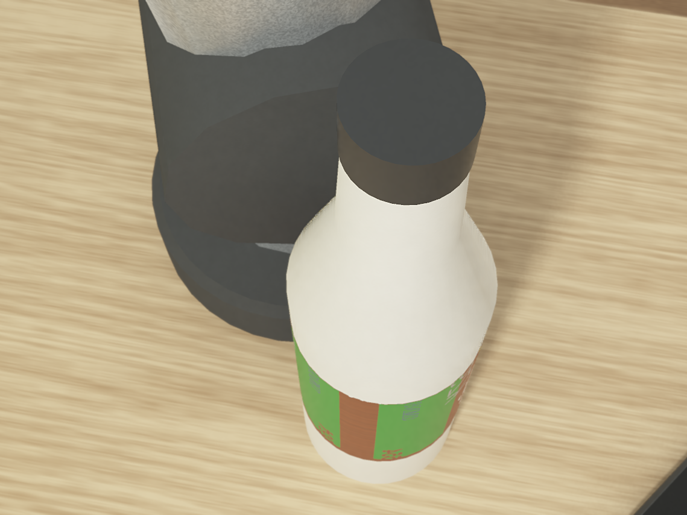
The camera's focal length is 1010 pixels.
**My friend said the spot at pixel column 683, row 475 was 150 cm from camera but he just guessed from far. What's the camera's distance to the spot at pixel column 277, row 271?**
About 40.1 cm.

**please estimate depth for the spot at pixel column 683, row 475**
Depth: 39.5 cm.

